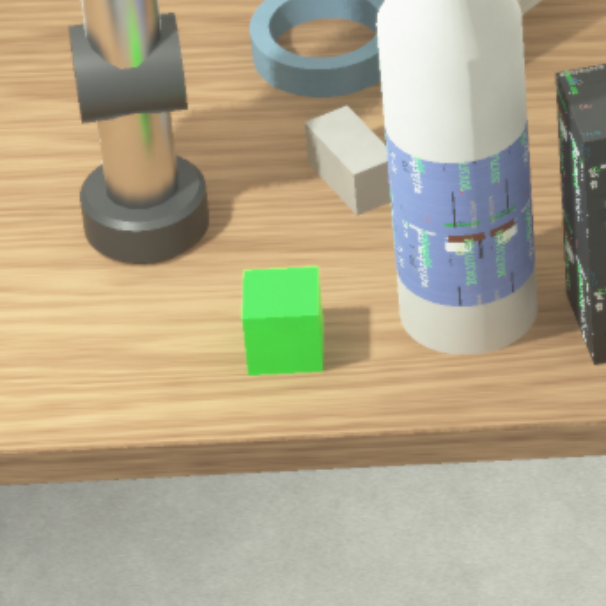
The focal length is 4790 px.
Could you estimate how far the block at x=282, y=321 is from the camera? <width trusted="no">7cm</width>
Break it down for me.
Actual size ≈ 5.0 cm
Endpoints: (243, 323), (323, 319)
Size in the image = sqrt((323 - 243)^2 + (323 - 319)^2) = 80 px
Distance = focal length * actual size / size in the image = 4790 * 5.0 / 80 = 299.4 cm
